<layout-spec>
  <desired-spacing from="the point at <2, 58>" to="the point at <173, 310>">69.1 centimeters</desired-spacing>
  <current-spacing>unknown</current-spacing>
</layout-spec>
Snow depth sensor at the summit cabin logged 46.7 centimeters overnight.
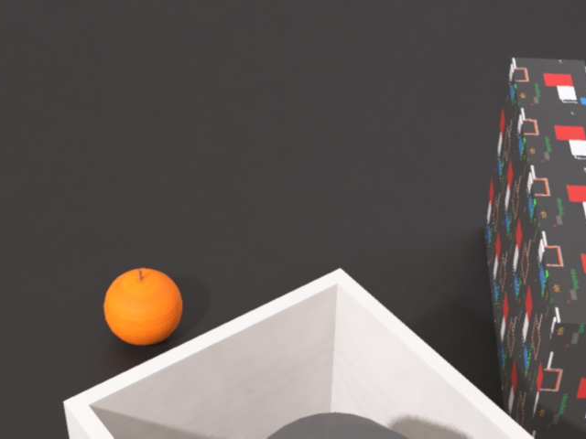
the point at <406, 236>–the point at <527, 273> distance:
24.4 centimeters
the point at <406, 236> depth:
103.7 centimeters
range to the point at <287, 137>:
115.5 centimeters
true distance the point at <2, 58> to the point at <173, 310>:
50 centimeters
